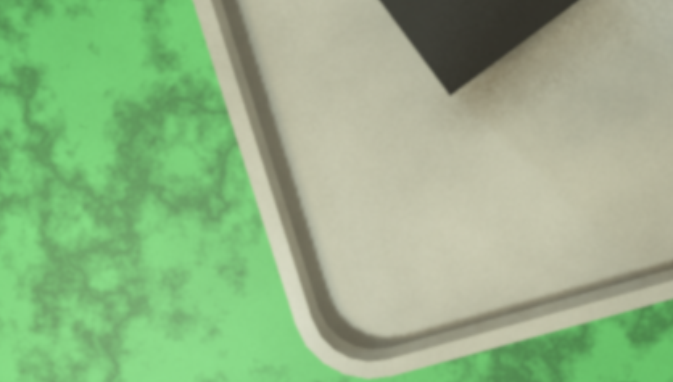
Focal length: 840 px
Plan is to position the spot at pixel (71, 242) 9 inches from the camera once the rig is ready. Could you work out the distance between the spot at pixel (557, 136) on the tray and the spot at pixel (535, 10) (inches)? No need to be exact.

2 inches

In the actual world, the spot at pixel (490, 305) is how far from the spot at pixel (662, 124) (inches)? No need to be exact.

3 inches

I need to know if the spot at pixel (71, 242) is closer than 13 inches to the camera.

yes

